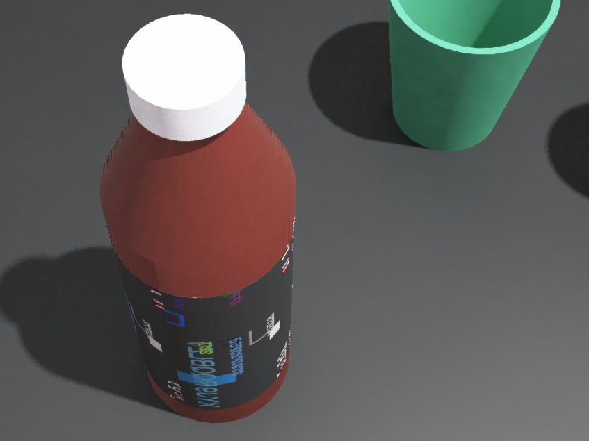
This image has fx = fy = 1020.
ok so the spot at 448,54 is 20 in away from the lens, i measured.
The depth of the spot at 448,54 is 20 in.
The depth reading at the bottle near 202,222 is 14 in.
